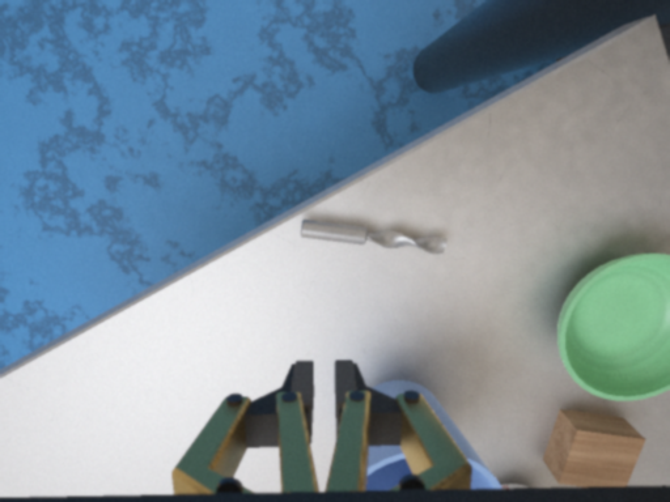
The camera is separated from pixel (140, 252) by 0.963 metres.
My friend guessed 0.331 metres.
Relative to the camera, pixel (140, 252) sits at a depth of 0.963 metres.
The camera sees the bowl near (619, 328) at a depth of 0.28 metres.
